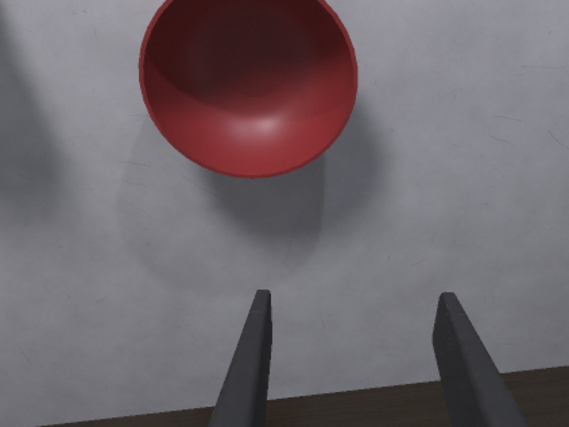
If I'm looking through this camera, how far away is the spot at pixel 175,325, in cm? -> 52.7 cm.
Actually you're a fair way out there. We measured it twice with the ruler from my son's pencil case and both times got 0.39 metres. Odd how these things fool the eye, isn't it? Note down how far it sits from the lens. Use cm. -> 39 cm.
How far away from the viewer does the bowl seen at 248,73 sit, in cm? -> 28.1 cm.
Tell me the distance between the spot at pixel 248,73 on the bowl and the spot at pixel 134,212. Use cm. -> 12.1 cm.
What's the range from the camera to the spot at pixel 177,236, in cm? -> 34.5 cm.
